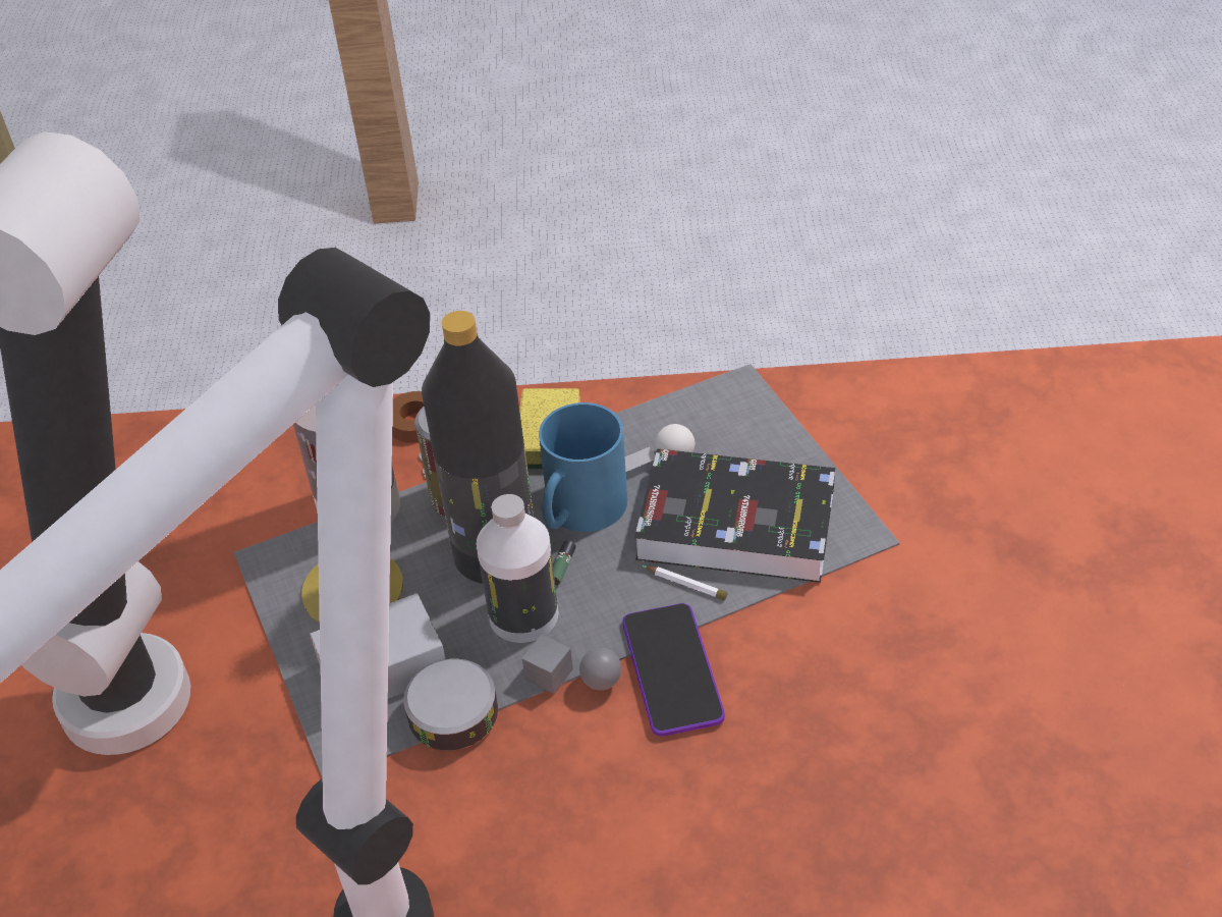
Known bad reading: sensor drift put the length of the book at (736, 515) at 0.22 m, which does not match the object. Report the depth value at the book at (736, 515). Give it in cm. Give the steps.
Actual size ≈ 18.9 cm
Opposite edges: (644, 502), (828, 525)
Apparent size = √((828 - 644)² + (525 - 502)²) = 185 px
Focal length ≈ 1490 px
Distance from the camera = focal length × actual size / apparent size = 1490 × 18.9 / 185 = 152.2 cm
